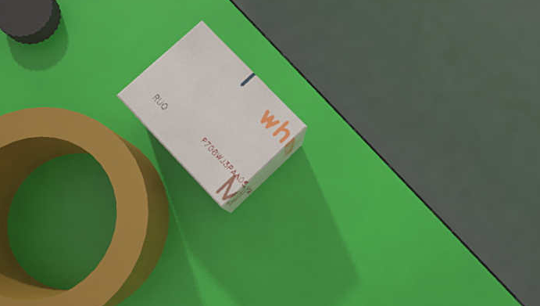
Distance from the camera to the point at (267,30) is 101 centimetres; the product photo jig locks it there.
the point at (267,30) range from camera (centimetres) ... 101
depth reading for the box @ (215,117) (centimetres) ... 19.5
